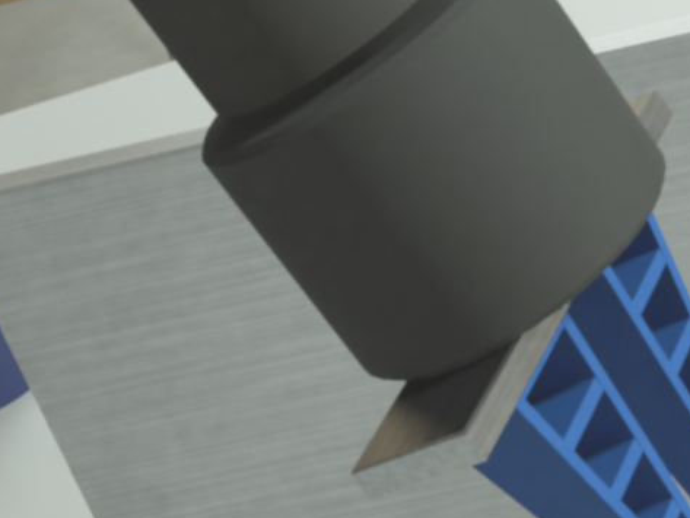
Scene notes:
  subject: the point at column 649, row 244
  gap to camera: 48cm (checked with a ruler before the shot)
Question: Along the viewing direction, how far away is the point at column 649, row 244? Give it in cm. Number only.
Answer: 48

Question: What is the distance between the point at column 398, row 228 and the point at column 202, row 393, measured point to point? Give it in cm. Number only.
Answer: 24.9

